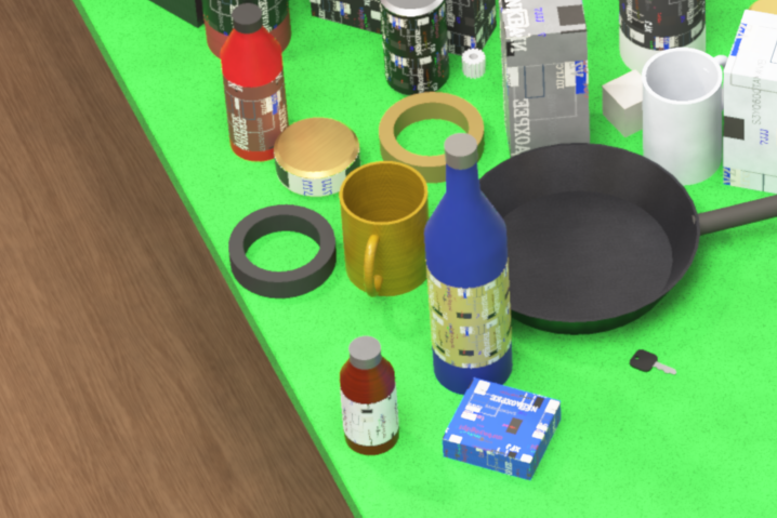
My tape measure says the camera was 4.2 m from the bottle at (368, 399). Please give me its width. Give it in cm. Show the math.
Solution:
Depth ≈ 420.0 cm (from the question)
Edge pixels: (341, 398), (396, 393)
Apparent size = √((396 − 341)² + (398 − 393)²) = 55 px
Focal length ≈ 4290 px
True size = depth × apparent size ÷ focal length = 420.0 × 55 ÷ 4290 = 5.4 cm
